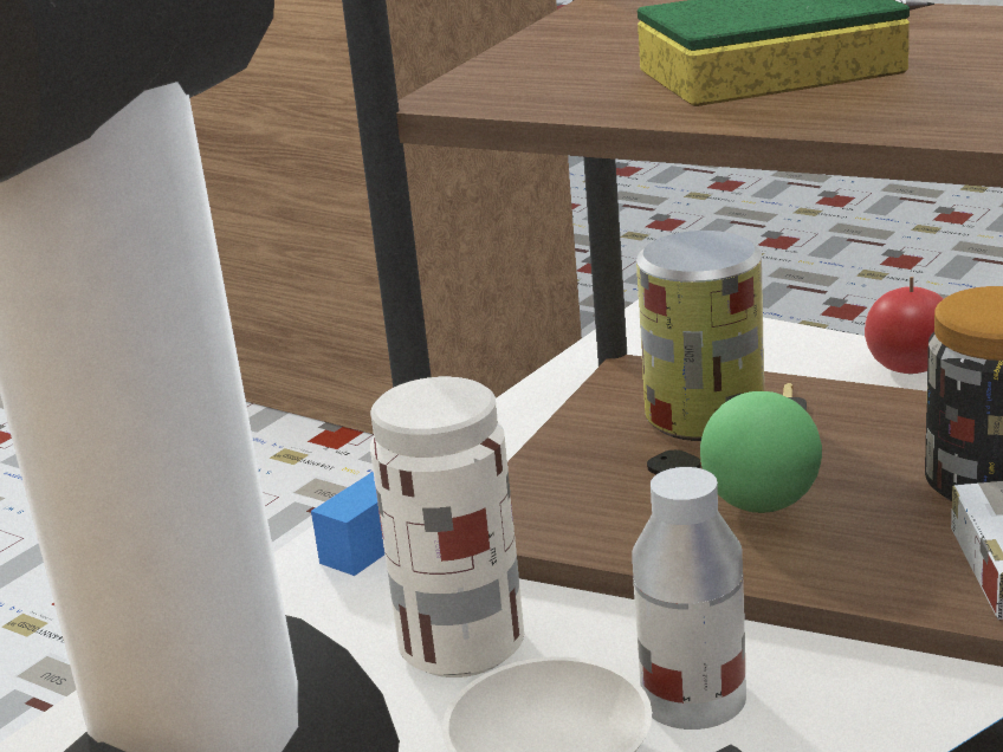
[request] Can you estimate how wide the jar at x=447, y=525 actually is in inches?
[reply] It measures about 2.4 inches.
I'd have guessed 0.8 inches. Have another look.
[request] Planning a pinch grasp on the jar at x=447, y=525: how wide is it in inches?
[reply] 2.4 inches or so.
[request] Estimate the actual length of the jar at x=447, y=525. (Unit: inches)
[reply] 5.8 inches.
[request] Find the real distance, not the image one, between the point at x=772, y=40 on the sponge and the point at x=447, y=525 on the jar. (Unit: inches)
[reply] Estimated: 10.8 inches.
